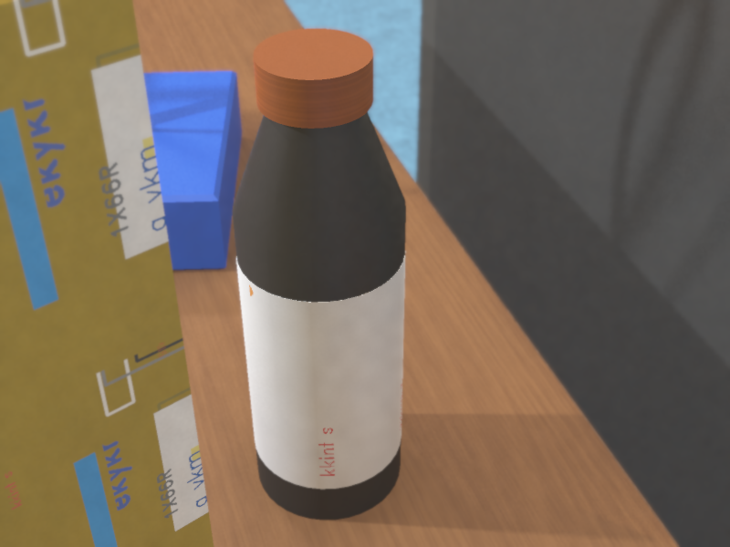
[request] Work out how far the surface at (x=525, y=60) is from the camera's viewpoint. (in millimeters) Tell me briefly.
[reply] The surface at (x=525, y=60) has a depth from the camera of 657 mm.
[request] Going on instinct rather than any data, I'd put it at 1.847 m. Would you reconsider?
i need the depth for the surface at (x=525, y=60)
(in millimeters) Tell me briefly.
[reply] The distance from the camera to the surface at (x=525, y=60) is 657 mm.
